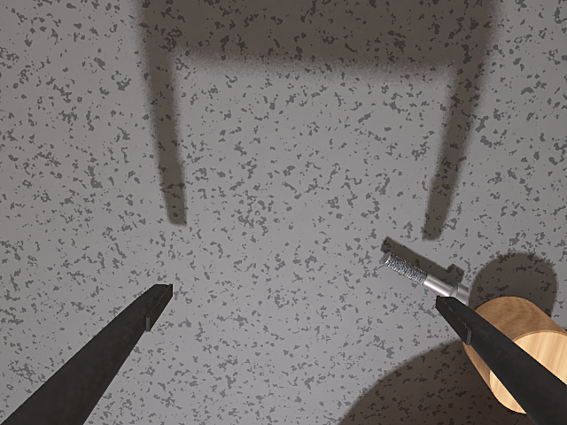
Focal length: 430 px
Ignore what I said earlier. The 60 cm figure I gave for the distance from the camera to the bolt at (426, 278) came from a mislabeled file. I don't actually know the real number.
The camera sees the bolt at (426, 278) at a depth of 17 cm.
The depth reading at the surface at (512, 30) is 16 cm.
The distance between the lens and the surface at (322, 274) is 18 cm.
